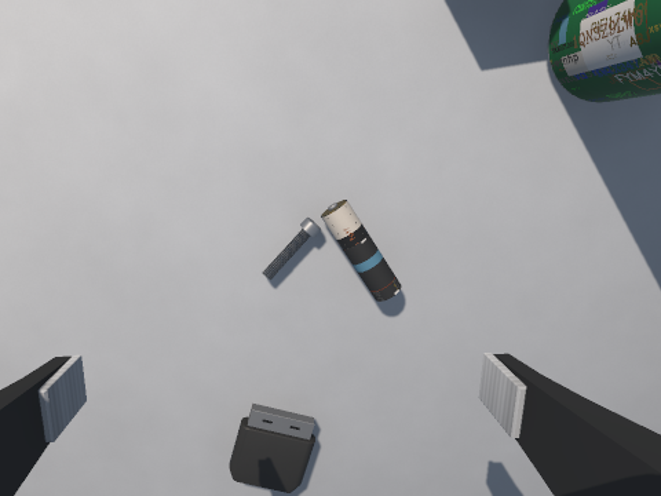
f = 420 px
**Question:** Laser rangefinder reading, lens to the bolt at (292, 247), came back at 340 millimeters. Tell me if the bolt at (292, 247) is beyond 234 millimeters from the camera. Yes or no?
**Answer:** Yes.

